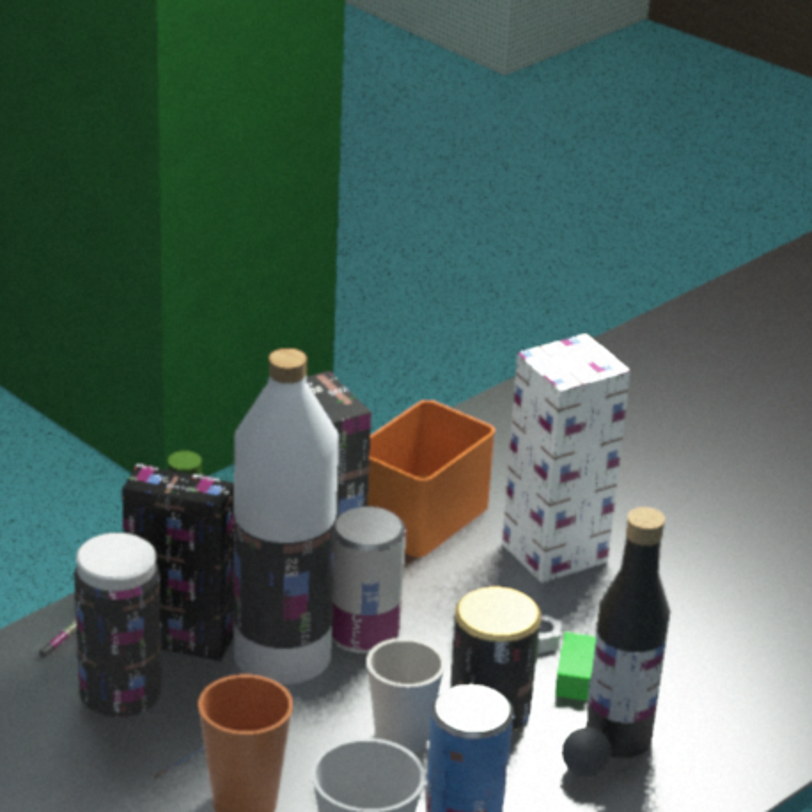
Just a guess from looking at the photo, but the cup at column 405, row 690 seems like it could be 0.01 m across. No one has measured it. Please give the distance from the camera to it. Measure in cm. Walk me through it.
Actual size ≈ 5.5 cm
Edge pixels: (370, 687), (434, 701)
Apparent size = sqrt((434 - 370)^2 + (701 - 687)^2) = 66 px
Focal length ≈ 2530 px
Depth = focal length * actual size / apparent size = 2530 * 5.5 / 66 = 210.8 cm
